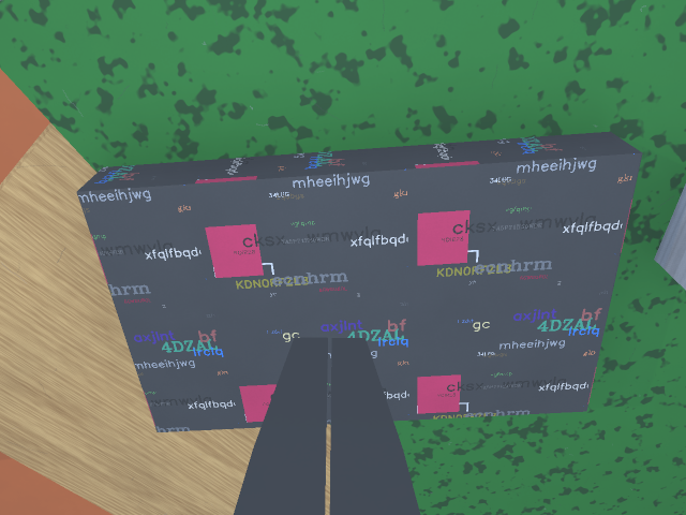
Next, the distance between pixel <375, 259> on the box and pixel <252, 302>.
The distance is about 5.9 cm.
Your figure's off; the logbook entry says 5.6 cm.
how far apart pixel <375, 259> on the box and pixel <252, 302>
5.6 cm, as you mentioned.
